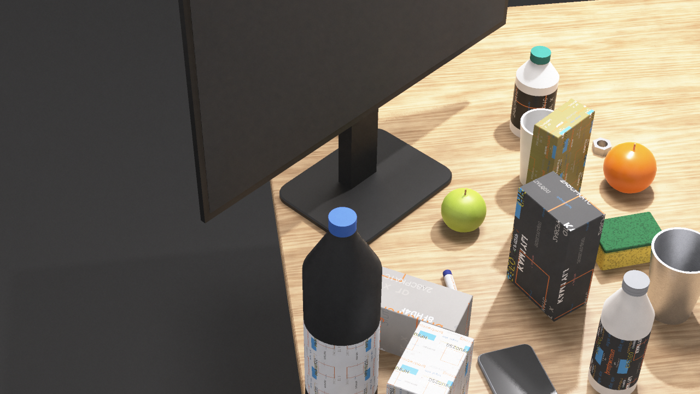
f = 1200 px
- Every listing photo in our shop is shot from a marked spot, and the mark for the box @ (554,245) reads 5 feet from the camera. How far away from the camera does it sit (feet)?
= 5
